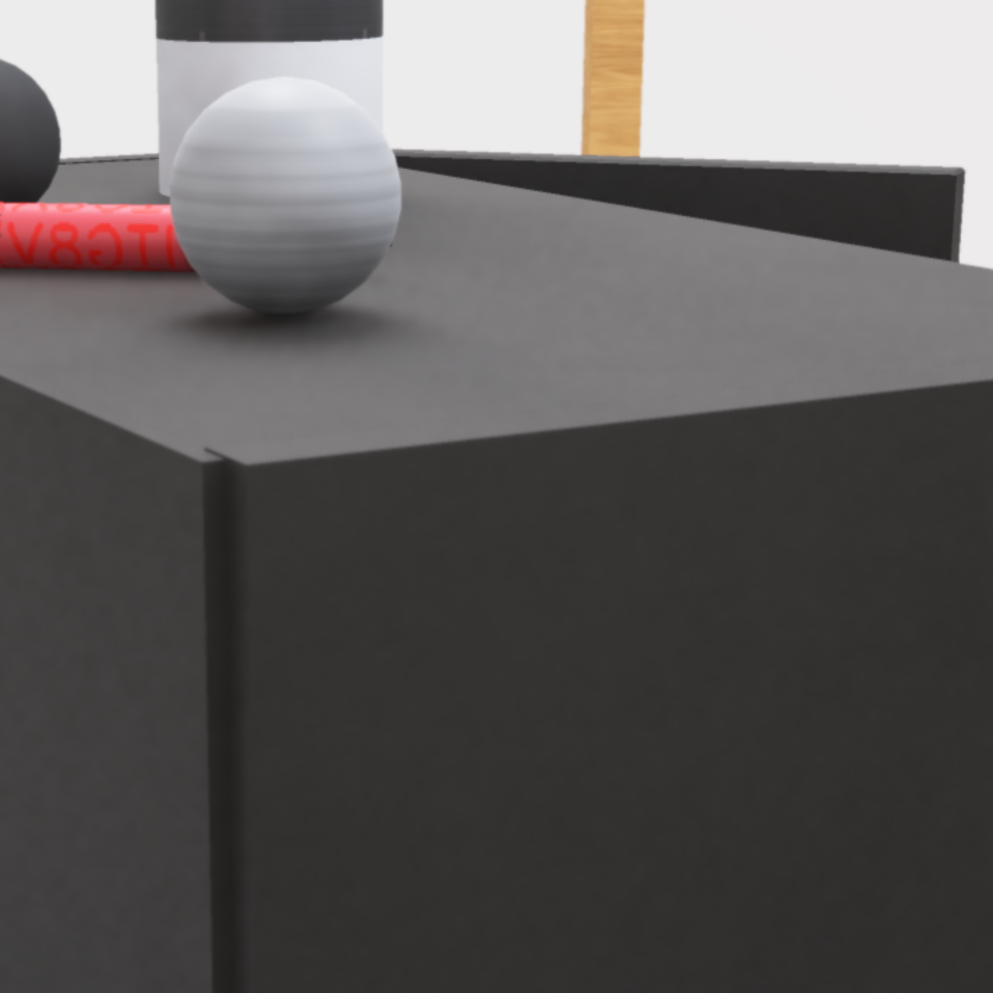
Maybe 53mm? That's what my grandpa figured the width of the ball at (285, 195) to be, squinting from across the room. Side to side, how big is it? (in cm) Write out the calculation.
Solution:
Depth ≈ 45.8 cm
Edges: (170, 195), (399, 195)
Size in pixels = 399 − 170 = 229 px
Focal length ≈ 2530 px
True size = depth × size in pixels ÷ focal length = 45.8 × 229 ÷ 2530 = 4.1 cm
